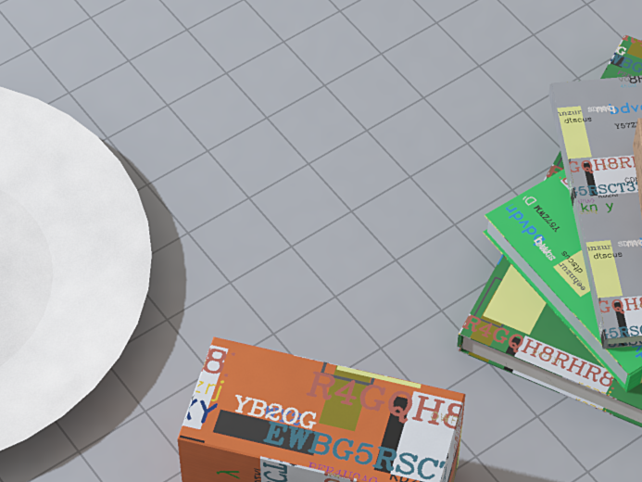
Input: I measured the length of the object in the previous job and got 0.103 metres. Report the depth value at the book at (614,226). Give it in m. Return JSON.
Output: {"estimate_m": 1.171}
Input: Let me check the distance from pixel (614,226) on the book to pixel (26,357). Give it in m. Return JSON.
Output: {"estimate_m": 0.324}
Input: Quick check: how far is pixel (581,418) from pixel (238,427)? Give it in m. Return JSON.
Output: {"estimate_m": 0.199}
